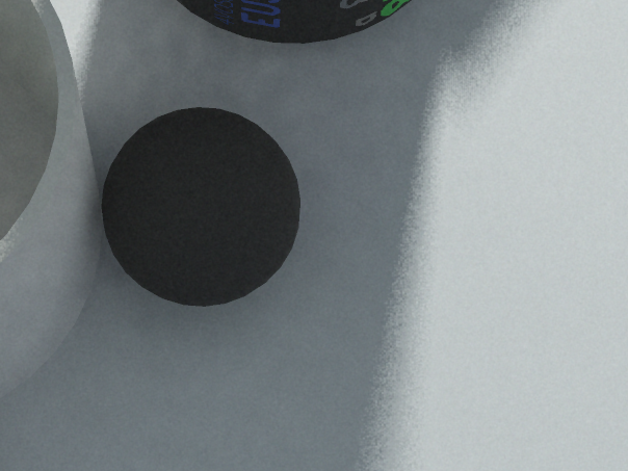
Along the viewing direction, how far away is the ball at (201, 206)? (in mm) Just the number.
471
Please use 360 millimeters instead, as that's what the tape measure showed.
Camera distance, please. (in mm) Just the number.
360
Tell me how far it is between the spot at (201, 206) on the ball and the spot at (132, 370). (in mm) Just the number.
36
